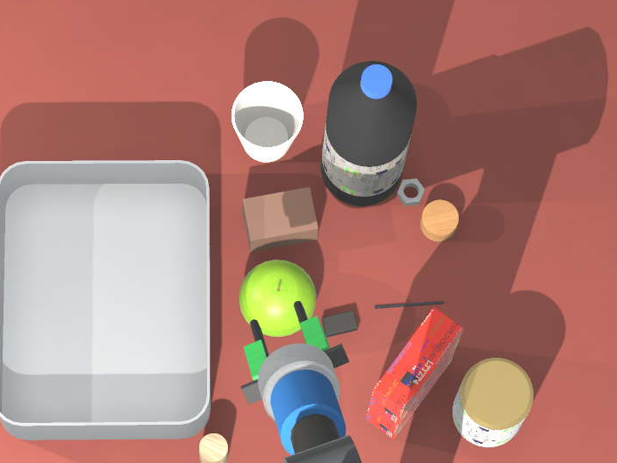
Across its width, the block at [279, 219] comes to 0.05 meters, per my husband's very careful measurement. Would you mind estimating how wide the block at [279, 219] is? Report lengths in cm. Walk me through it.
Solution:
Physical span ≈ 5.0 cm (from the question)
So the width is 5.0 cm.
